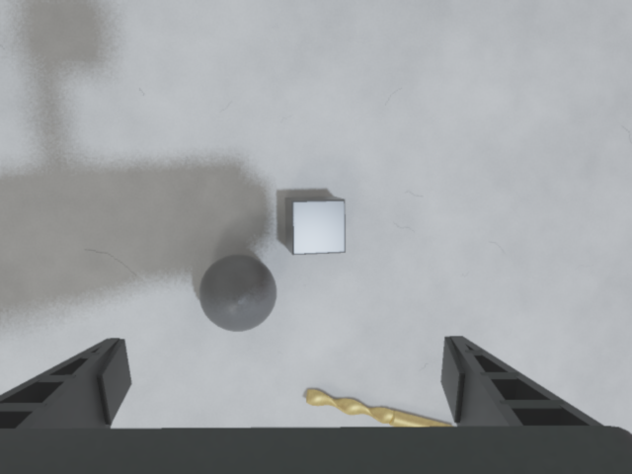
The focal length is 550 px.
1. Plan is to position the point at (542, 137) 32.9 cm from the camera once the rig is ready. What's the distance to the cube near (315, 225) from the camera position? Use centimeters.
approx. 30 cm
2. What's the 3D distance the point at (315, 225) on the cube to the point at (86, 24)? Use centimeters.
approx. 16.3 cm
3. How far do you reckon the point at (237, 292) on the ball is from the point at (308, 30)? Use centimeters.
approx. 15.4 cm
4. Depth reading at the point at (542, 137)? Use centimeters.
approx. 34.9 cm
